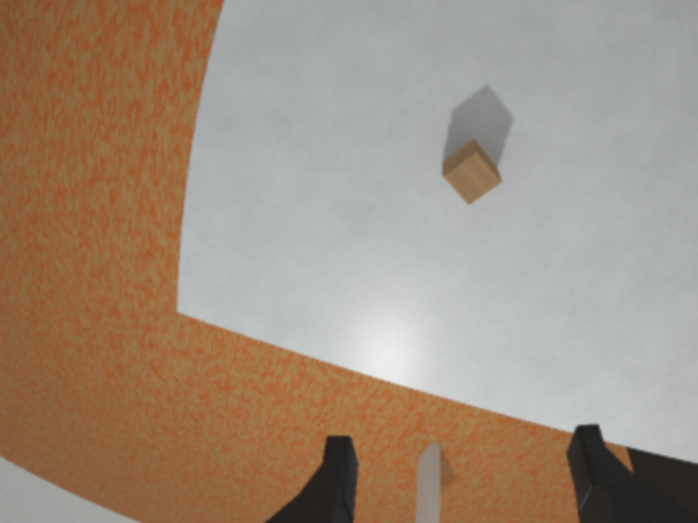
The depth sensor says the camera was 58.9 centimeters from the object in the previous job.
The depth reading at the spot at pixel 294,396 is 207 centimeters.
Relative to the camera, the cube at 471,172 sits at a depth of 38.1 centimeters.
